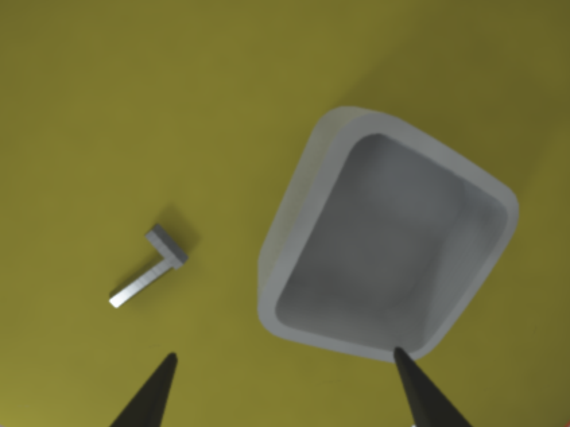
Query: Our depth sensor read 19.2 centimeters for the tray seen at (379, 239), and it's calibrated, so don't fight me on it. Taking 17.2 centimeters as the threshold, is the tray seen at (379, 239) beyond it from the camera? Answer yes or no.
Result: yes
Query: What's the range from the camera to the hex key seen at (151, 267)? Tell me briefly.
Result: The camera is 18.3 centimeters from the hex key seen at (151, 267).
